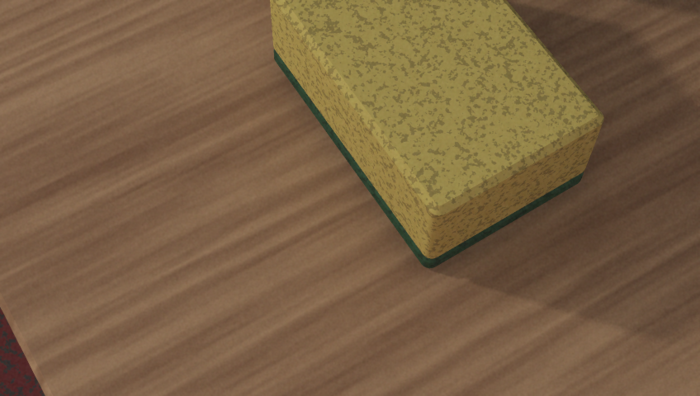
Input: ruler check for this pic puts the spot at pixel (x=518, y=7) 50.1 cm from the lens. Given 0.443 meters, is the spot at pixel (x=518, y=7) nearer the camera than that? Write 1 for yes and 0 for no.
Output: 0
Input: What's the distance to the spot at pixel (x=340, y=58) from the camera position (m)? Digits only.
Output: 0.432
